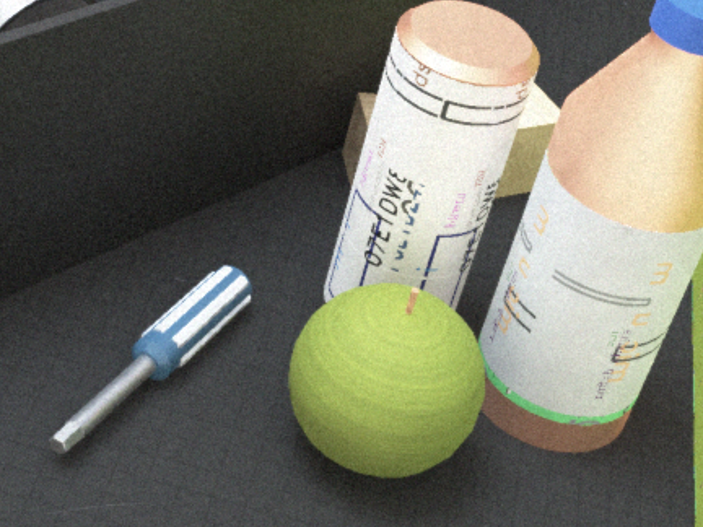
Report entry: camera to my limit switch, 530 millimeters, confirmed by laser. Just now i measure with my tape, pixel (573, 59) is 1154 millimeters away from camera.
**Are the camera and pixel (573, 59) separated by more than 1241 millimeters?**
No.

